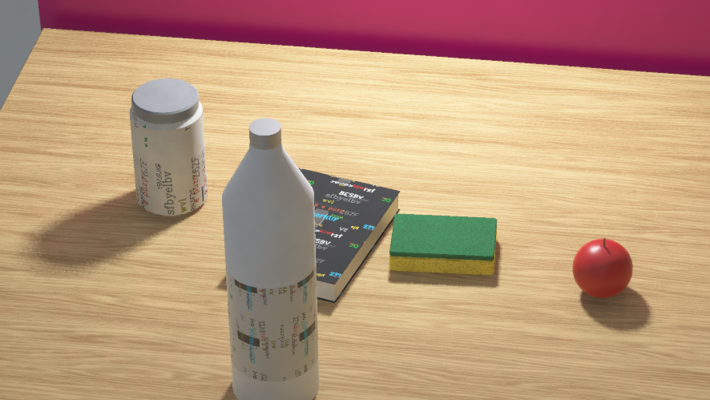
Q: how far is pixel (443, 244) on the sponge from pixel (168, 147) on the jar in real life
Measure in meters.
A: 0.32 metres
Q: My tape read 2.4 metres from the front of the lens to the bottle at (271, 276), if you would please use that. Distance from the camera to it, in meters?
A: 2.4 metres
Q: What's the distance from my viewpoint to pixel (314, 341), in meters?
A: 2.49 metres
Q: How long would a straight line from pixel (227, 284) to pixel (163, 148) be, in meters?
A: 0.35 metres
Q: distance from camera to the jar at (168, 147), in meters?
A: 2.75 metres
